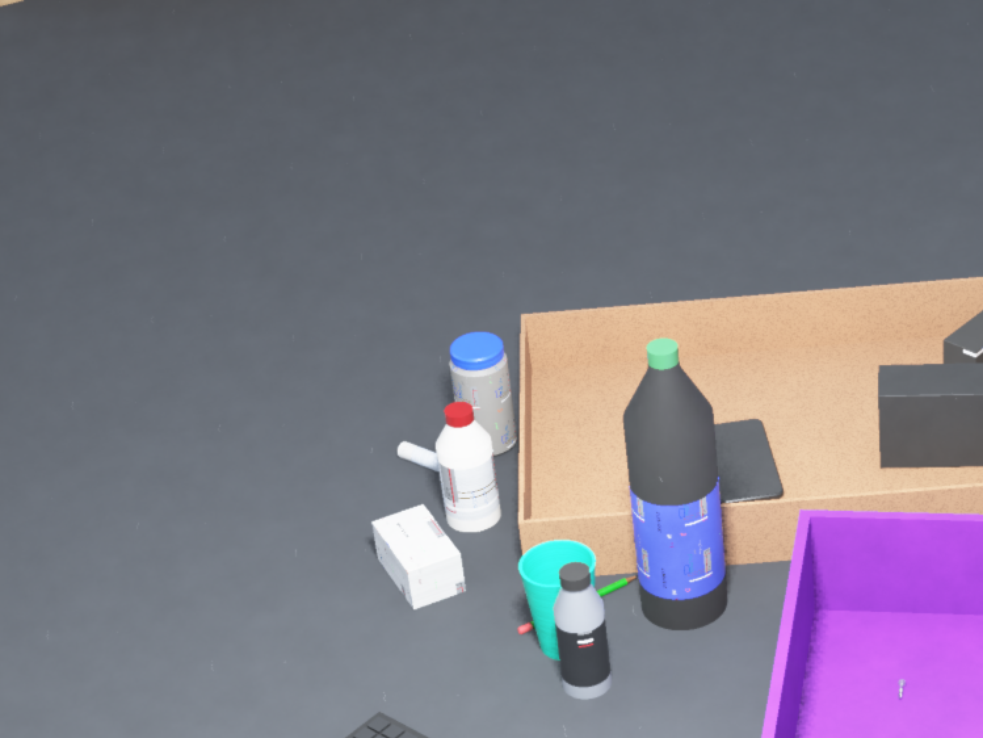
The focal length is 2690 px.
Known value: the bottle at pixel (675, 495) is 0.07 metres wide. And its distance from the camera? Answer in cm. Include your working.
Actual span: about 7.0 cm (your figure)
Edge pixels: (631, 488), (718, 480)
Apparent span = sqrt((718 - 631)^2 + (488 - 480)^2) = 87 px
Distance from the camera = focal length * actual span / apparent span = 2690 * 7.0 / 87 = 216.4 cm
